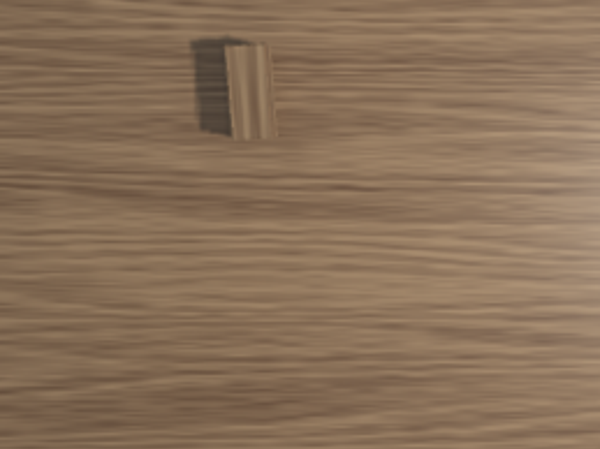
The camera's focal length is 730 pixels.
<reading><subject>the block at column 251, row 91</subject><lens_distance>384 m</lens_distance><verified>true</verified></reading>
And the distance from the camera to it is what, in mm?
About 384 mm, going by the photo. Is 384 m a typo?
